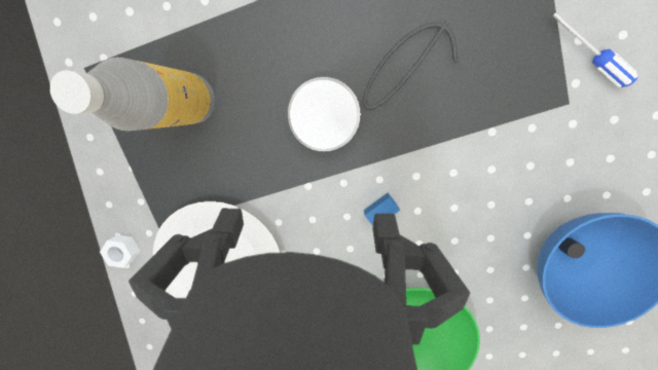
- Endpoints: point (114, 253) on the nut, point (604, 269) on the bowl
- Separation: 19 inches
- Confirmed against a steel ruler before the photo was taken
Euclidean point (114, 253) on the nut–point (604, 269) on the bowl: 19 inches.
